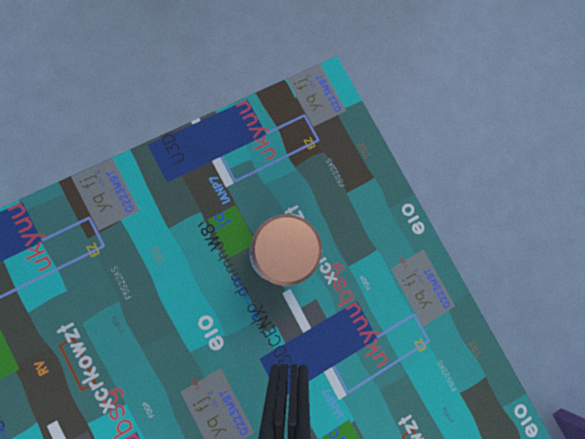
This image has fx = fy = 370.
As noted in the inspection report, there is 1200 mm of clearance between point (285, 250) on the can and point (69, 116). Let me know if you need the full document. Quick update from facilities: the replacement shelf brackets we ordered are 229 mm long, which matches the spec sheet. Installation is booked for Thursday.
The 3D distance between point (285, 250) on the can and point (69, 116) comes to 1200 mm.
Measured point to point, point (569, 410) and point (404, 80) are 1317 mm apart.
